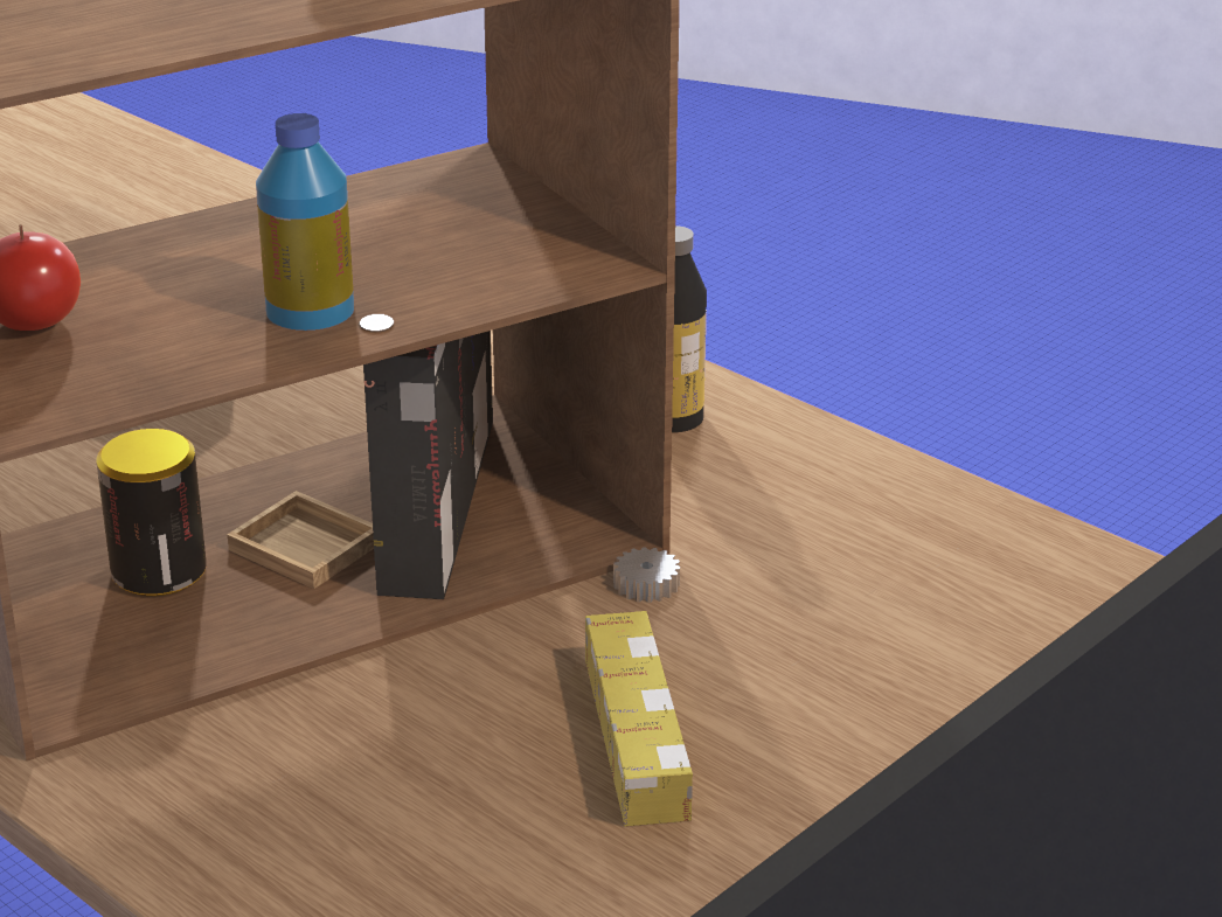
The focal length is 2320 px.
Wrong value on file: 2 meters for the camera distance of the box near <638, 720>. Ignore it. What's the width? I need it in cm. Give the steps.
Depth ≈ 157.3 cm
Opposite edges: (602, 726), (673, 709)
Size in the image = √((673 − 602)² + (726 − 709)²) = 73 px
True size = depth × size in the image / focal length = 157.3 × 73 / 2320 = 4.9 cm
